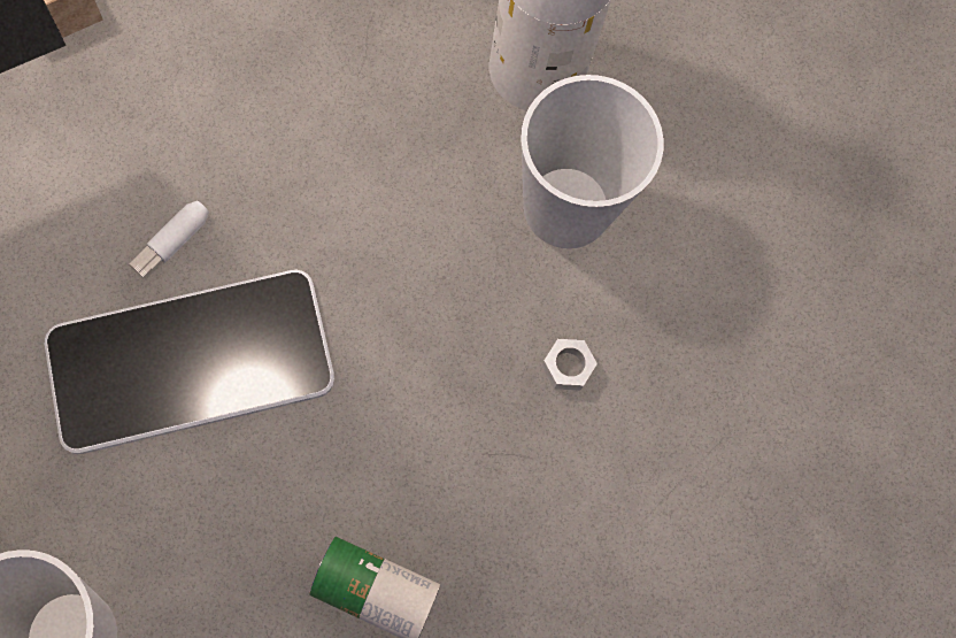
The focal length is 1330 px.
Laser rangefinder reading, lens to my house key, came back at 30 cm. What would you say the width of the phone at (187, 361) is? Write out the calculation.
Depth: about 74.9 cm
Edge pixels: (171, 297), (200, 425)
Size in pixels = sqrt((200 - 171)^2 + (425 - 297)^2) = 131 px
Real size = depth * size in pixels / focal length = 74.9 * 131 / 1330 = 7.4 cm
